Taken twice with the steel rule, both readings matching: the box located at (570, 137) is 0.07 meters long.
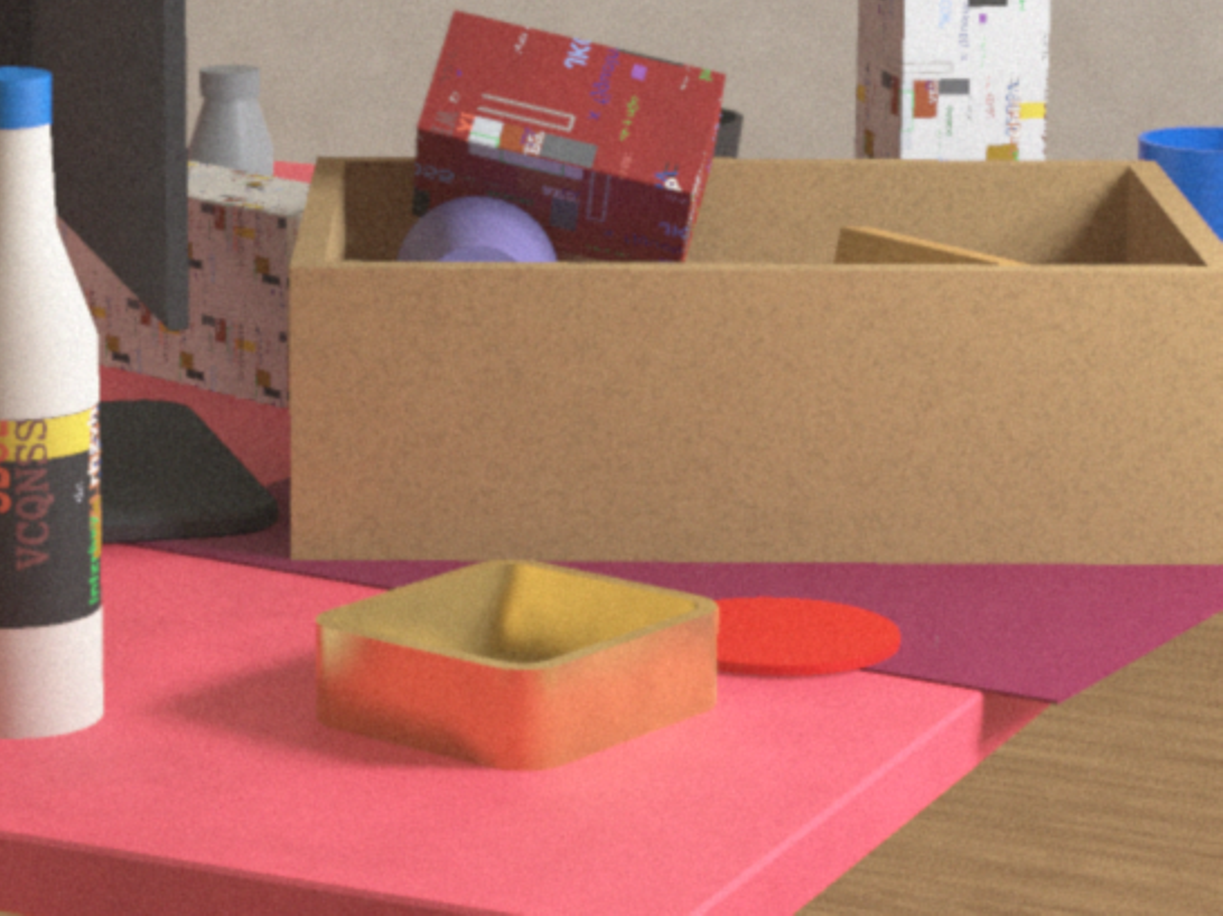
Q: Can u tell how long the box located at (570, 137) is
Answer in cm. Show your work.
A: Real size = 7.0 cm (given)
So the length is 7.0 cm.
